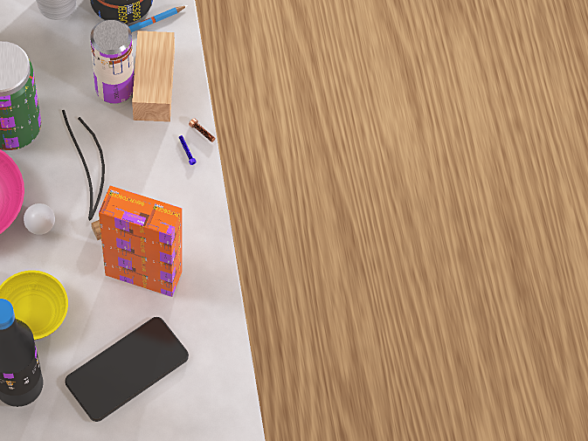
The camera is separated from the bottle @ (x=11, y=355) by 1.83 metres.
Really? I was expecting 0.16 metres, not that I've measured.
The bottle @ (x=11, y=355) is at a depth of 1.83 metres.
